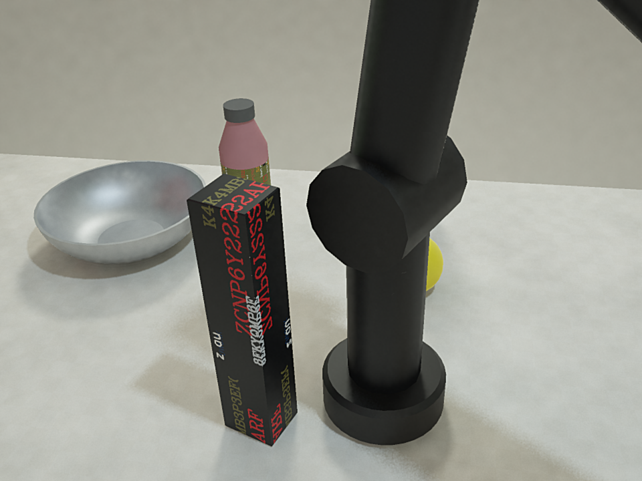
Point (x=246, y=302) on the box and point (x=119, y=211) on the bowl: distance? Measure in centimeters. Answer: 39.1
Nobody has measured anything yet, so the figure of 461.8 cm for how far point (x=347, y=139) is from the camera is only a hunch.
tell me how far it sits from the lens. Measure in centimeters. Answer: 231
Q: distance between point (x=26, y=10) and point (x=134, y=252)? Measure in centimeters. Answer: 400
